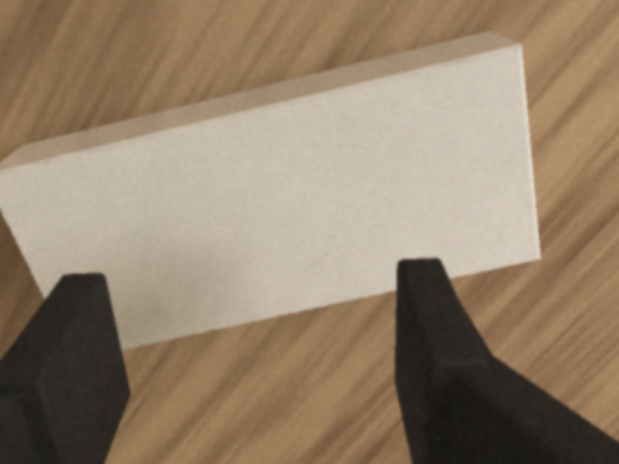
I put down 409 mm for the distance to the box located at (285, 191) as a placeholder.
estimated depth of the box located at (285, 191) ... 115 mm
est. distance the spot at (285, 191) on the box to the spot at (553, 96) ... 65 mm
